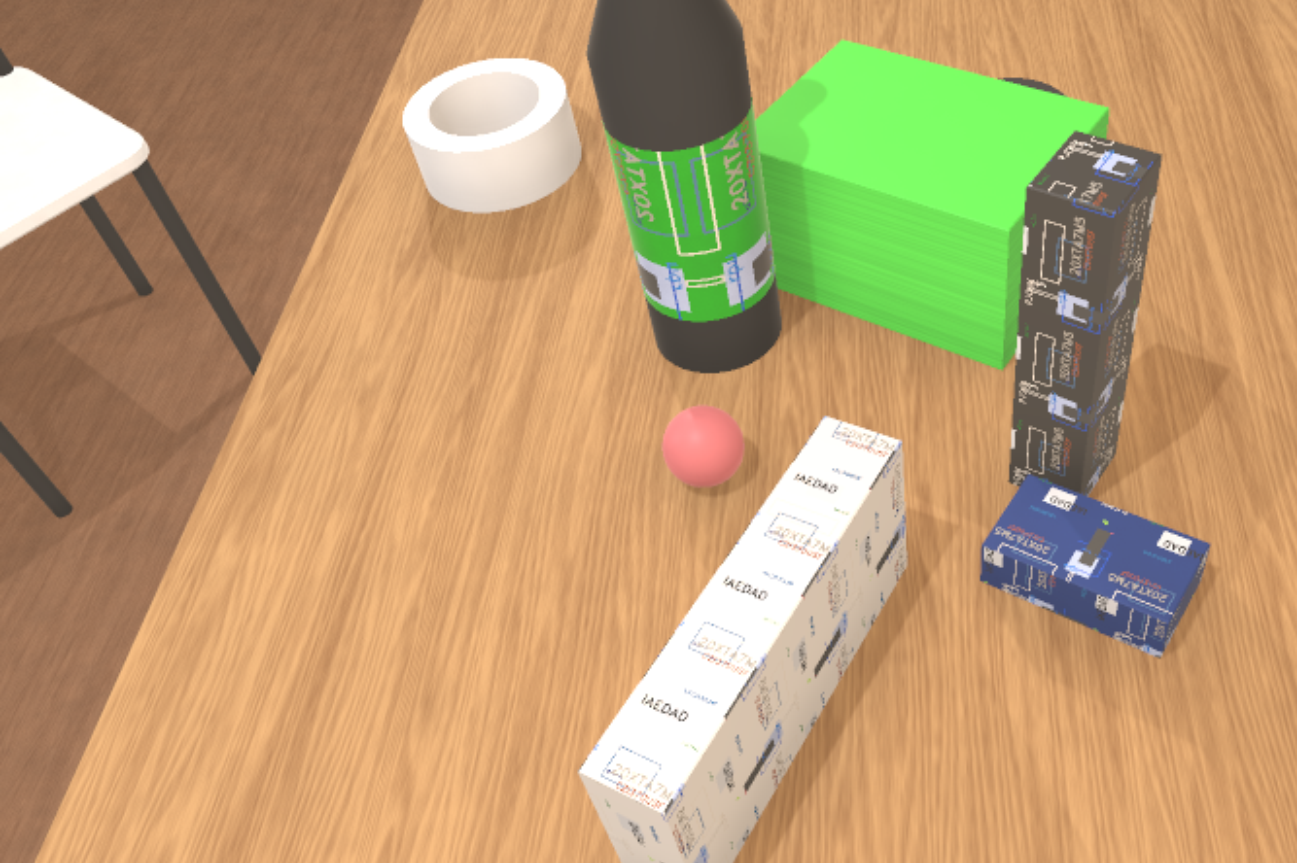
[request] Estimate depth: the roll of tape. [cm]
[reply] 80.6 centimetres
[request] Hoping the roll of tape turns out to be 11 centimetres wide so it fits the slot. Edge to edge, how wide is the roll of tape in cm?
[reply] 10.6 centimetres
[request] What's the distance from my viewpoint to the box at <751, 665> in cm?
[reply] 47.4 centimetres
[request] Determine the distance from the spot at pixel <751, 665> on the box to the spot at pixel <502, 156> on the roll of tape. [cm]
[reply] 46.7 centimetres
